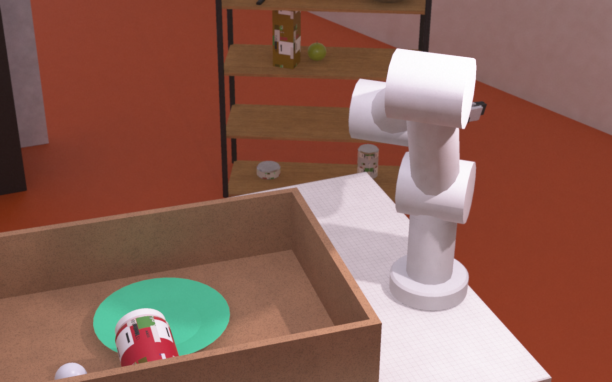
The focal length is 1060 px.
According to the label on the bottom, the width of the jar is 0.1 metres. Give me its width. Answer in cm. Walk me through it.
True size ≈ 10.0 cm (as stated)
So the width is 10.0 cm.
